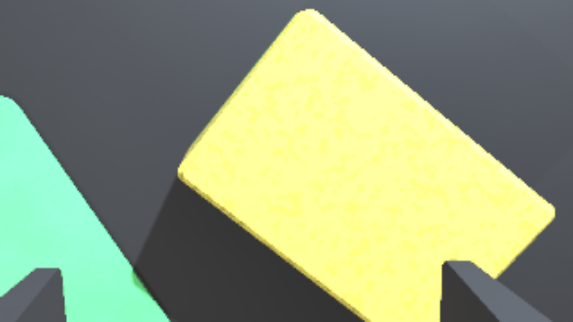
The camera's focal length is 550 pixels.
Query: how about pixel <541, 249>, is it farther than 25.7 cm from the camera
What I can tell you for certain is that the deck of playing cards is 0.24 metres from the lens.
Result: nope
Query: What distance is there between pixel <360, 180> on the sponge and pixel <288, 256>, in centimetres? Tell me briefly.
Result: Straight line: 3.3 cm.
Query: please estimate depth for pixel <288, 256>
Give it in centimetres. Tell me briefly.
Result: Maybe 18 cm.
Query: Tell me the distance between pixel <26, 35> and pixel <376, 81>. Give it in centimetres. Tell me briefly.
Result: It comes to 12.5 cm.
